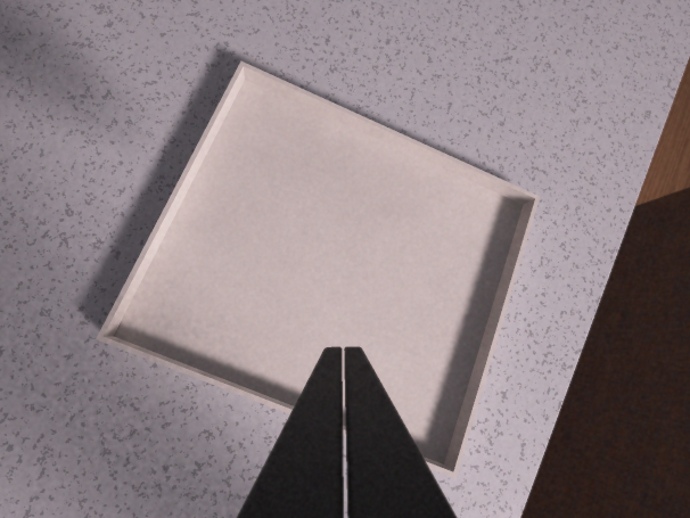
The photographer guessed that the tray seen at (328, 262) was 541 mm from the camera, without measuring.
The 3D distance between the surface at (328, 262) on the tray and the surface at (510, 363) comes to 139 mm.
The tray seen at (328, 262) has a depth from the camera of 267 mm.
